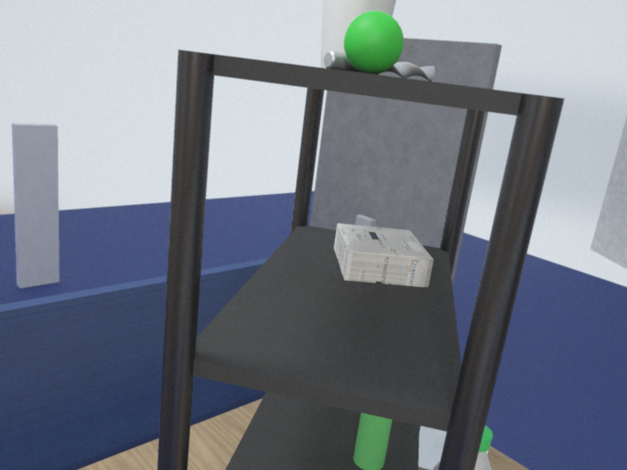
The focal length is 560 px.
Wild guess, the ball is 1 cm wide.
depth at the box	46 cm.
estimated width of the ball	4 cm.
